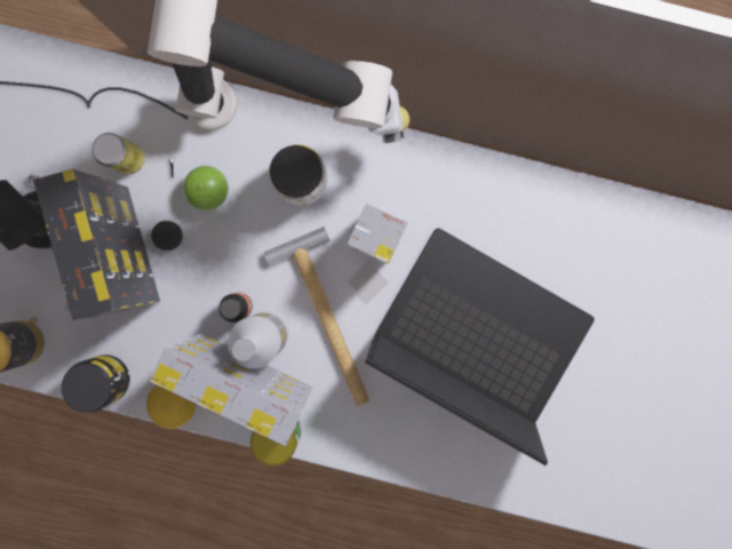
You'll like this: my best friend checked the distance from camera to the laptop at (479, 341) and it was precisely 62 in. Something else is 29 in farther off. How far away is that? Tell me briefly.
It works out to 91 in.
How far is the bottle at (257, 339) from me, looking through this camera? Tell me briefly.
That's 53.2 in.
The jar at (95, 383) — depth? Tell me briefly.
The camera is 57.7 in from the jar at (95, 383).
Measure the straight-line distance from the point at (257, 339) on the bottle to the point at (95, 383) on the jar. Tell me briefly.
Straight line: 11.8 in.
